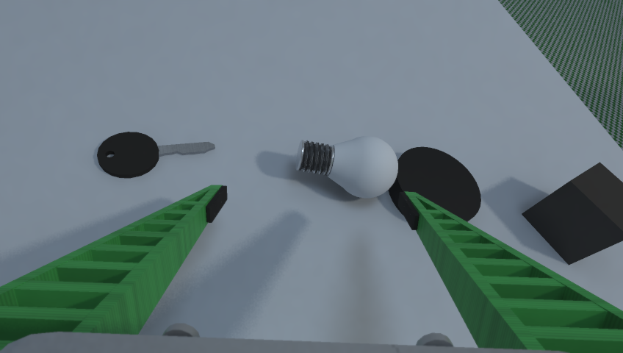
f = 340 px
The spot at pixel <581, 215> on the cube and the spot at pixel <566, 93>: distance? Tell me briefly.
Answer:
Around 19.2 centimeters.
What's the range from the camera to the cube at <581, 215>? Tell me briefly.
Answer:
Depth: 18.7 centimeters.
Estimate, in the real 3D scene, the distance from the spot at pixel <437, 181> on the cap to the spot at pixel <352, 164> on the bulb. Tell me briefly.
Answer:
Somewhere around 5.9 centimeters.
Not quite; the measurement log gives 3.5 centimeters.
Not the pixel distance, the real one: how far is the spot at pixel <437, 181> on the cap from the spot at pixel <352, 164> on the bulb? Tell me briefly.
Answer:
According to the information above, 3.5 centimeters.
